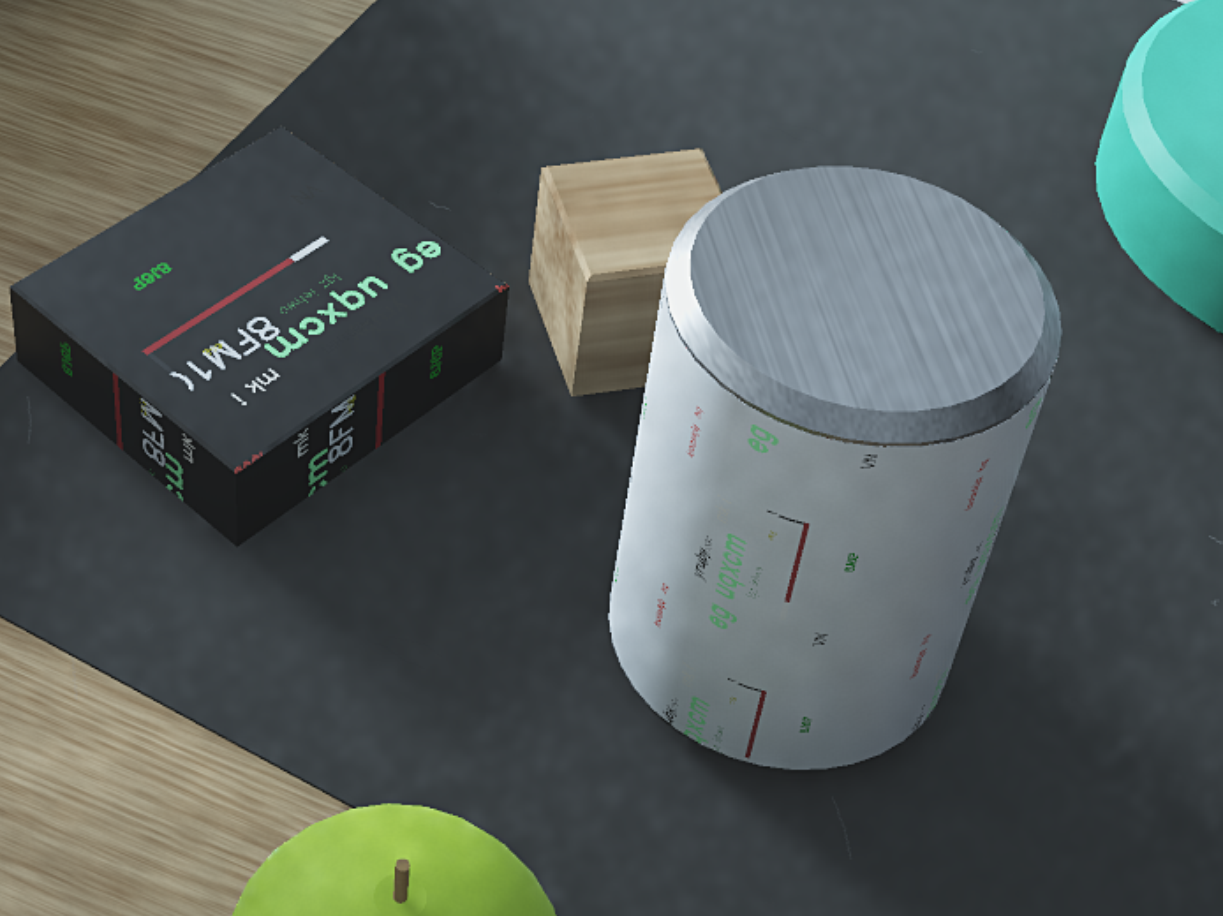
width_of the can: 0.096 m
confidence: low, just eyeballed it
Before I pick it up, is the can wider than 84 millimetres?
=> No
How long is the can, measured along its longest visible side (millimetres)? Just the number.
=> 125
